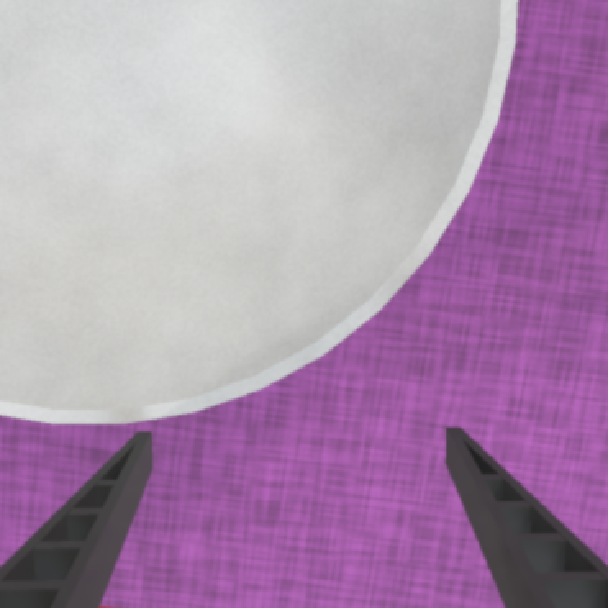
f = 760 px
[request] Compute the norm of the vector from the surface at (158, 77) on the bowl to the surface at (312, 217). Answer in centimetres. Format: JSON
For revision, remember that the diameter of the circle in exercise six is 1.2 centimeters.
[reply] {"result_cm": 4.8}
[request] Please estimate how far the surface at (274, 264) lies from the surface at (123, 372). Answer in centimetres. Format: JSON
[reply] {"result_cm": 4}
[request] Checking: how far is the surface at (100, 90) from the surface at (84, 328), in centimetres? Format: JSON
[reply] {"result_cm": 5.5}
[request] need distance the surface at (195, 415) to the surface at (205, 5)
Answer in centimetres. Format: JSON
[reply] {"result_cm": 10}
